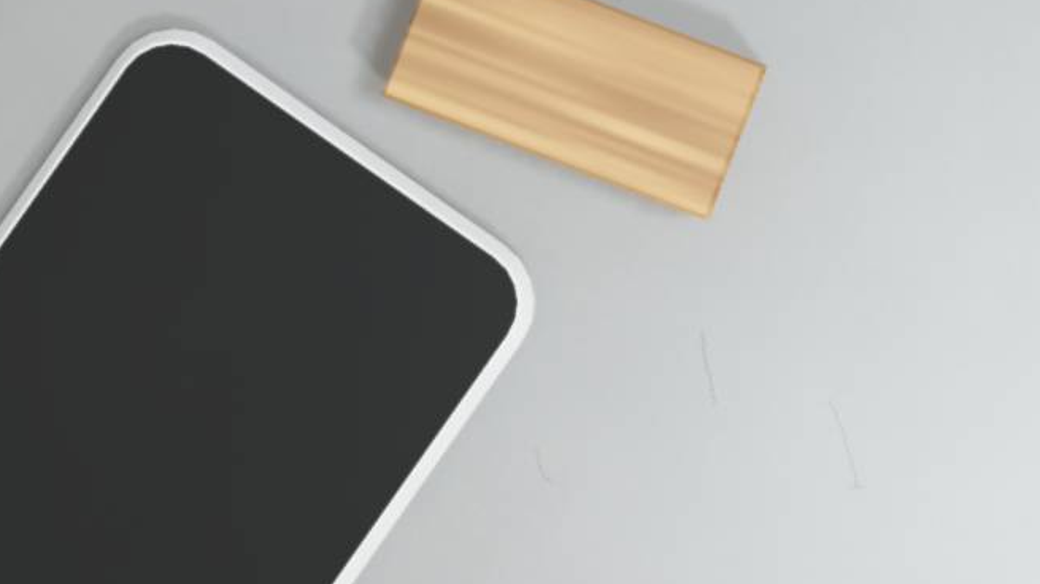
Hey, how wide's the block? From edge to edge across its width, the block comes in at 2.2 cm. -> 2.2 cm
